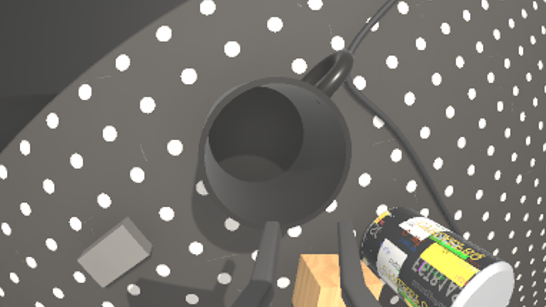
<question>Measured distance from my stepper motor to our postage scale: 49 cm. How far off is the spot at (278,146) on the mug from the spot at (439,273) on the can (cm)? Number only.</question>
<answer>14.1</answer>
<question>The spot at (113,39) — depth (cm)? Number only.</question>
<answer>85.6</answer>
